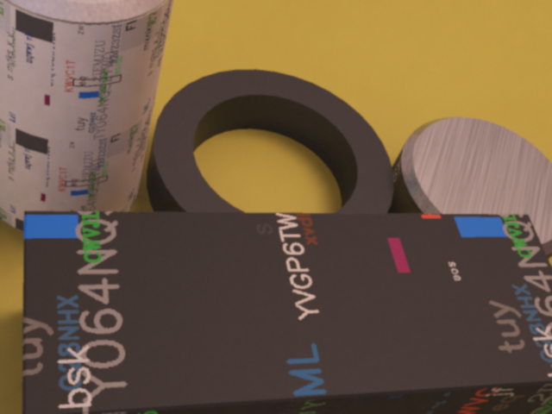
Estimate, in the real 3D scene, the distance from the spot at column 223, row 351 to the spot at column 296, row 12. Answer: Approx. 10.7 inches.
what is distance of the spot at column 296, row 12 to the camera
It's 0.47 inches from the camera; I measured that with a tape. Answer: That 0.47 inches doesn't fit this picture. I'd estimate 18.4 inches.
